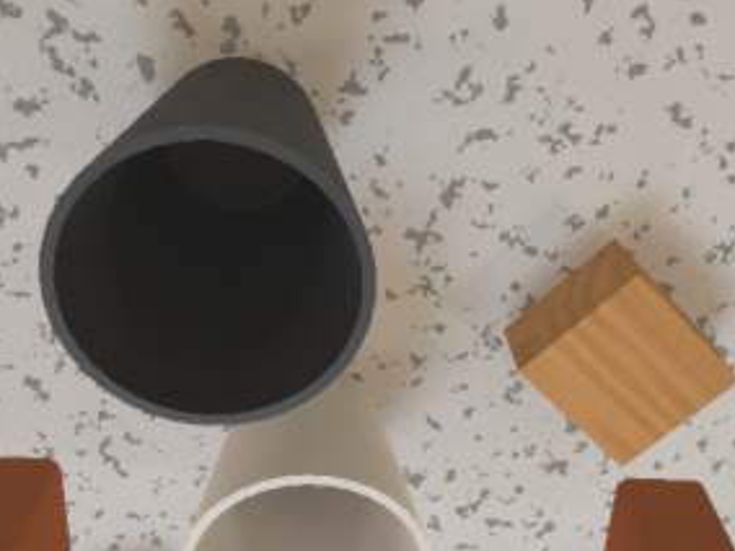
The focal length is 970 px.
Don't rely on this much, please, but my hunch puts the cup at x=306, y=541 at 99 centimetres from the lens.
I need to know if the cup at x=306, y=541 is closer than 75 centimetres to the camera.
Yes

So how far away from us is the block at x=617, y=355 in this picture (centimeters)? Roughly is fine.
31 centimetres

